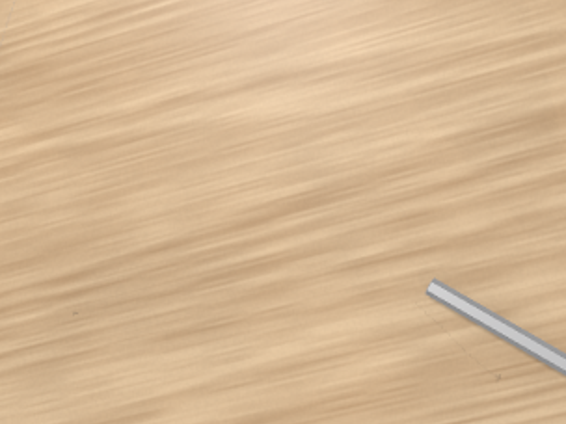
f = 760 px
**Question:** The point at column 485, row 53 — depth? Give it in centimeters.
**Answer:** 16.2

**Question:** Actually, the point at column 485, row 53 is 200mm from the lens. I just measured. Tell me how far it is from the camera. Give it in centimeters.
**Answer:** 20

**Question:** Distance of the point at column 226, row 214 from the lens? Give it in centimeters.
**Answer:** 21.7

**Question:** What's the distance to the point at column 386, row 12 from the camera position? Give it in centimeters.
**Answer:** 20.9

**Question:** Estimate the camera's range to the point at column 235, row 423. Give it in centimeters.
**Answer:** 21

